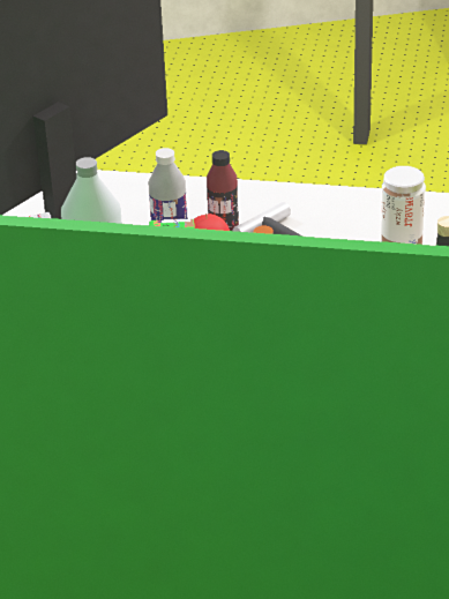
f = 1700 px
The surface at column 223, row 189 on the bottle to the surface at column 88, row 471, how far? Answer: 81 cm
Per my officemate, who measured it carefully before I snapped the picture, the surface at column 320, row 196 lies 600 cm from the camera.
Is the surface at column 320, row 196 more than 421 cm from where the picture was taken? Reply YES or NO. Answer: YES
